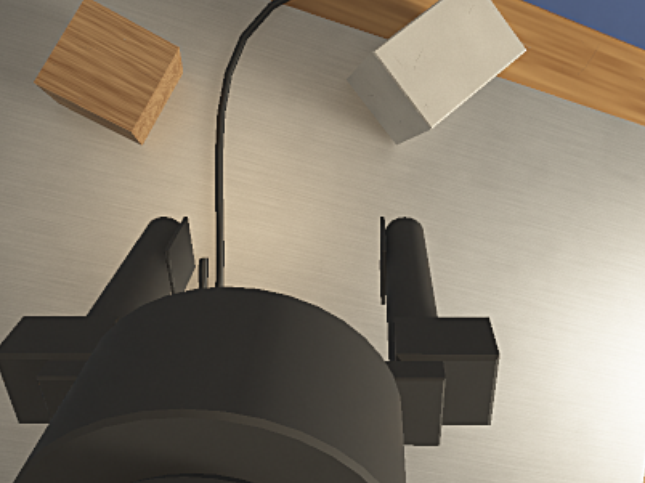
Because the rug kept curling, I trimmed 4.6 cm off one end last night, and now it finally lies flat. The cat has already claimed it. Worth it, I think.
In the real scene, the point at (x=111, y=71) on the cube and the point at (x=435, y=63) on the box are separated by 13.8 cm, point to point.
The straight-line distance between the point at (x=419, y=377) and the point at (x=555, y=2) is 114.3 cm.
